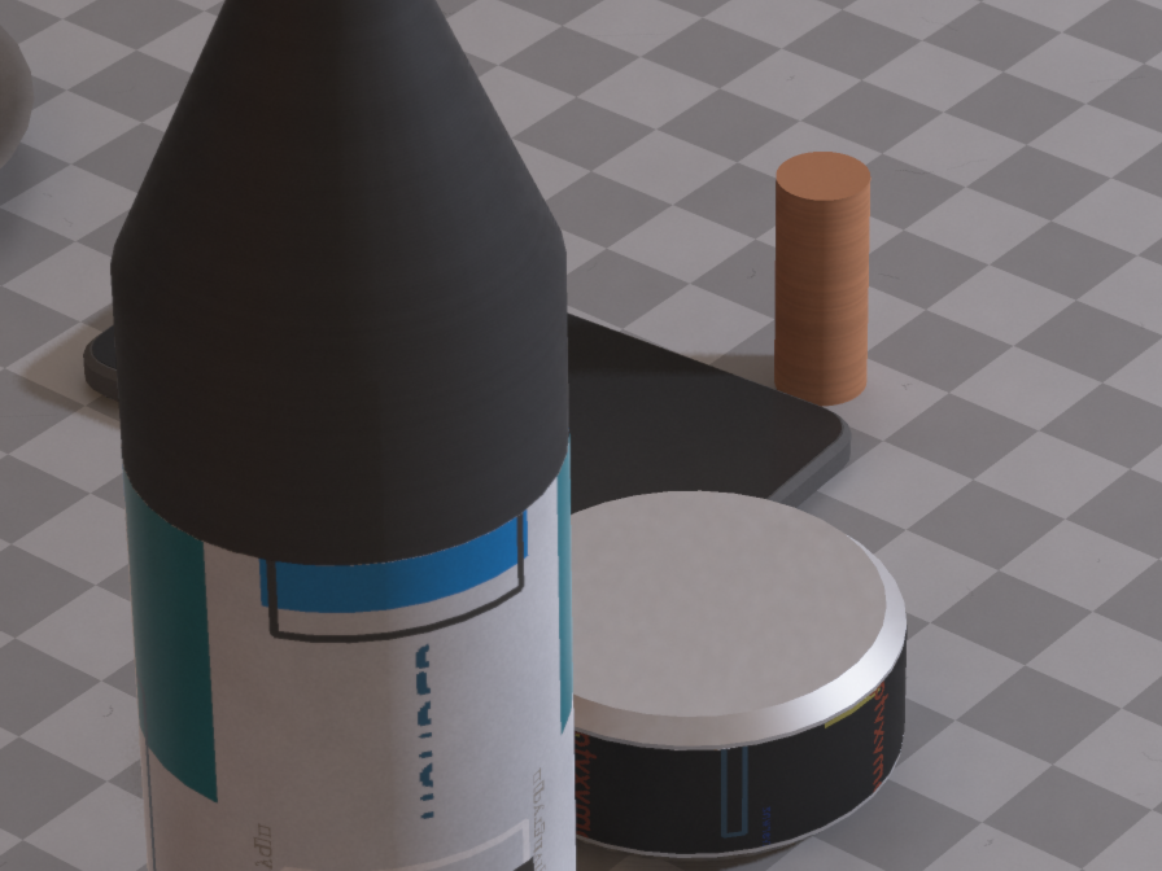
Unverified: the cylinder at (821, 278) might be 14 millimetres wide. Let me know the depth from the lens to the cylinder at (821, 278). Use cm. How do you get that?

Actual span ~ 2.0 cm
Opposite edges: (776, 278), (868, 279)
Span in the image = sqrt((868 - 776)**2 + (279 - 278)**2) = 92 px
Focal length ~ 5980 px
Distance from the camera = focal length * actual span / span in the image = 5980 * 2.0 / 92 = 130.0 cm
